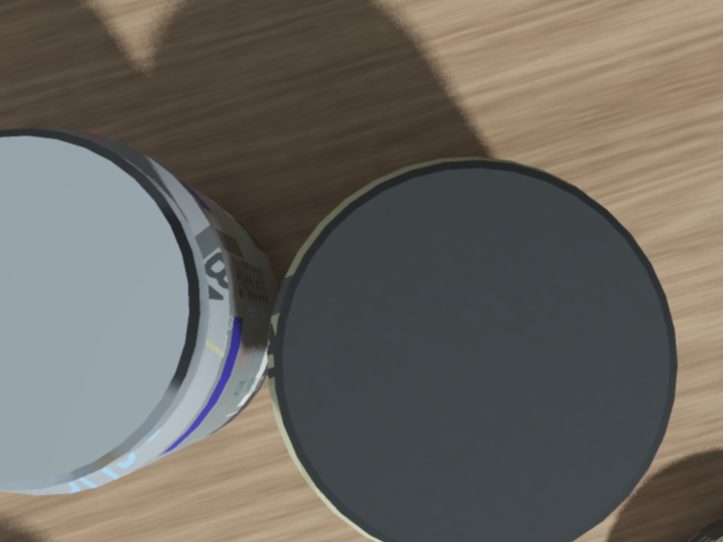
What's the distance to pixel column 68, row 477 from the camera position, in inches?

9.5 in

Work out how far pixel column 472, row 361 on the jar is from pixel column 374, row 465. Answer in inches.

1.1 in

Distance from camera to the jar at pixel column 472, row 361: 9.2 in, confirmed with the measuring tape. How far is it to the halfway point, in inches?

4.6 in

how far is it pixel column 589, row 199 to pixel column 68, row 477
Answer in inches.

4.8 in

